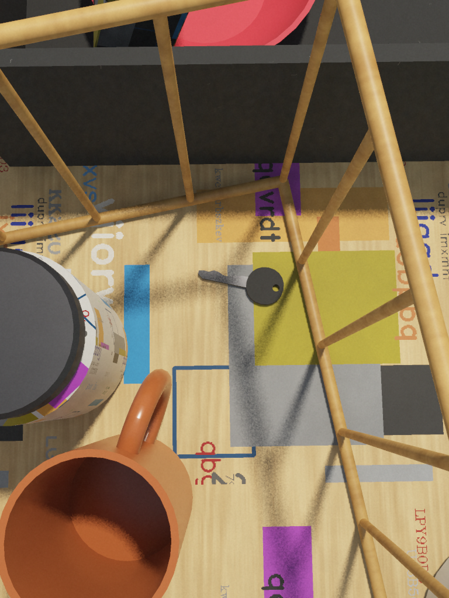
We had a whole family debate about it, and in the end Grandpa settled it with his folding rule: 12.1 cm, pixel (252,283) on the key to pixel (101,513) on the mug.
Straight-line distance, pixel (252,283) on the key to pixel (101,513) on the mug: 12.1 cm.
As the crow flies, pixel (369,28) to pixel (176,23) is 11.4 cm.
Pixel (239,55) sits 22.4 cm from the camera.
